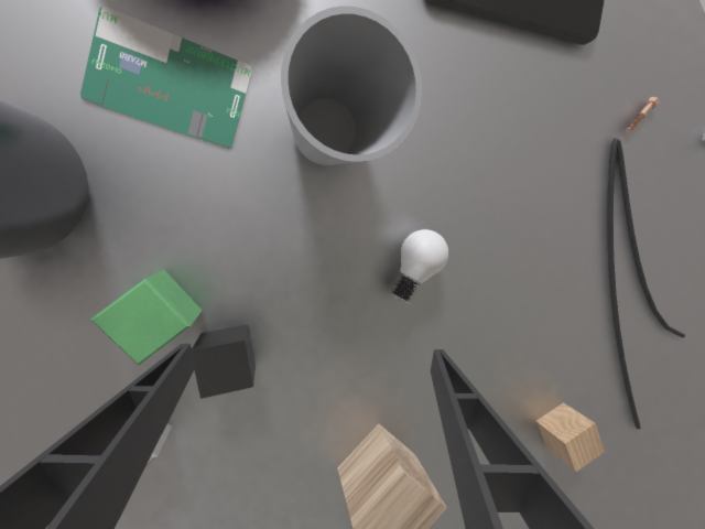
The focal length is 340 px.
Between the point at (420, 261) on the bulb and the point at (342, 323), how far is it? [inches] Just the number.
3
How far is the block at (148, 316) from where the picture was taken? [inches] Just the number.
7
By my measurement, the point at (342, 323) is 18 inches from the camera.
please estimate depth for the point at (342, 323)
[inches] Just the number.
18
